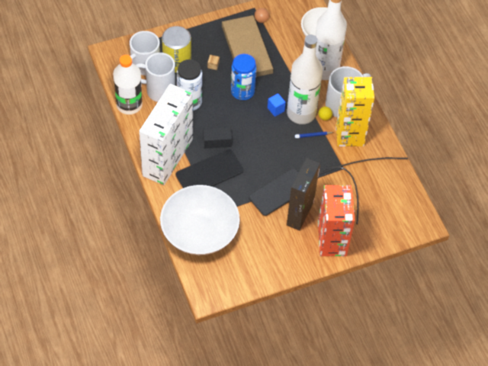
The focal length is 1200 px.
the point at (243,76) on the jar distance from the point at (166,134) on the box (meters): 0.3
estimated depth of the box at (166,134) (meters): 2.8
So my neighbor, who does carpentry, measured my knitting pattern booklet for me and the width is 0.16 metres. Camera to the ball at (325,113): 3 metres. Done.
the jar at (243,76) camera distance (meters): 3
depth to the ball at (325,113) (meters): 3
